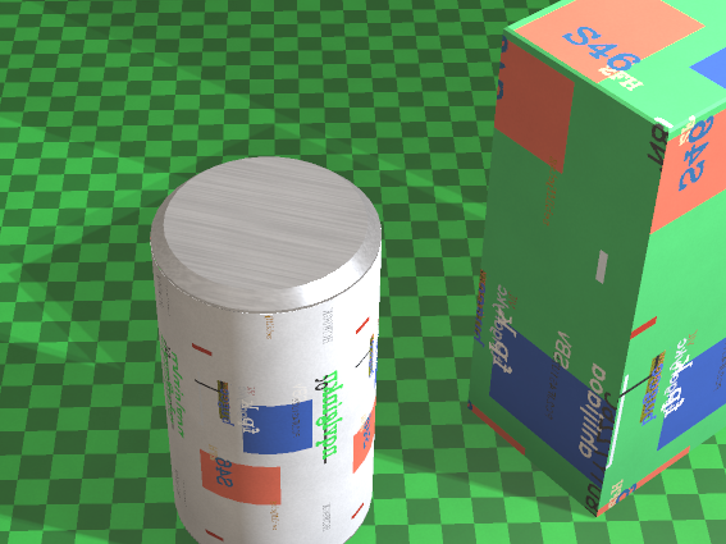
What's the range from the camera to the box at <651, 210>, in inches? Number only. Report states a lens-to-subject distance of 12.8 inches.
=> 12.8
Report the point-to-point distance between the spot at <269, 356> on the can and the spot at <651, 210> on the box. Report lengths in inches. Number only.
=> 3.3
